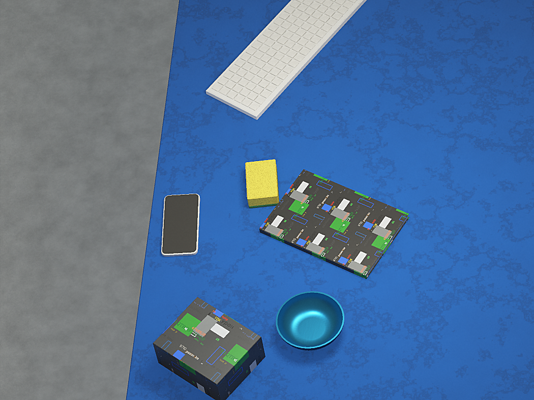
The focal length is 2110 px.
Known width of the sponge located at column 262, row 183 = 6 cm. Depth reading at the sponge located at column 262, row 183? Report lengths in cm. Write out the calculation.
Physical span = 6.0 cm (as stated)
Endpoints: (246, 185), (277, 182)
Apparent span = √((277 − 246)² + (185 − 182)²) = 31 px
Depth = focal length × physical span / apparent span = 2110 × 6.0 / 31 = 408.4 cm
